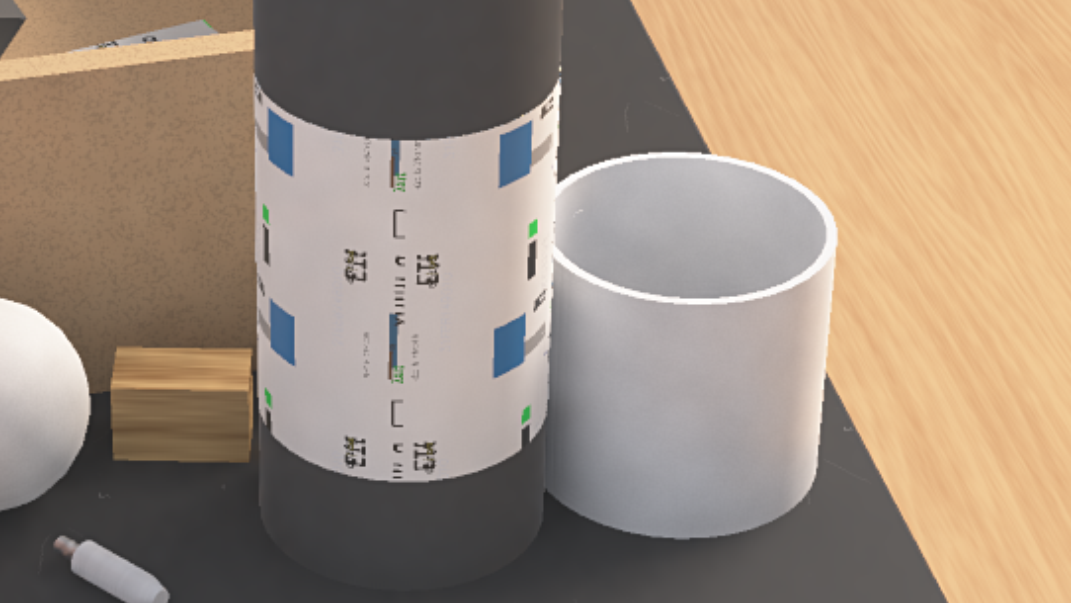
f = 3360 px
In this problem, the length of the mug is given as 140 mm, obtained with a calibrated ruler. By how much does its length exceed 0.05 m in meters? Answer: 0.09 m
